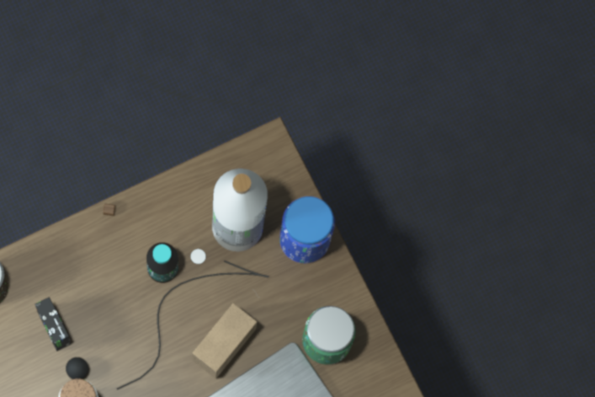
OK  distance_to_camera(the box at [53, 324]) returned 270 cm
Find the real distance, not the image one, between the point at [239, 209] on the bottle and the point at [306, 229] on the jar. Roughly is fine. Straight line: 11 cm.
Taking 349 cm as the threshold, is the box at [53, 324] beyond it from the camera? no
